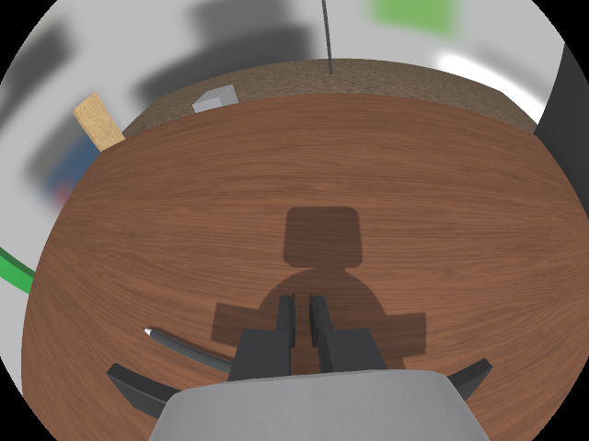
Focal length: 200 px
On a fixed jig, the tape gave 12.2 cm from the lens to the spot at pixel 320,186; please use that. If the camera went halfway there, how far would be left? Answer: 6.1 cm
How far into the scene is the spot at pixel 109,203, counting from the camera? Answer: 16.2 cm
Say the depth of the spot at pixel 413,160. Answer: 12.5 cm
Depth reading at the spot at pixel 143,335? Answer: 8.2 cm
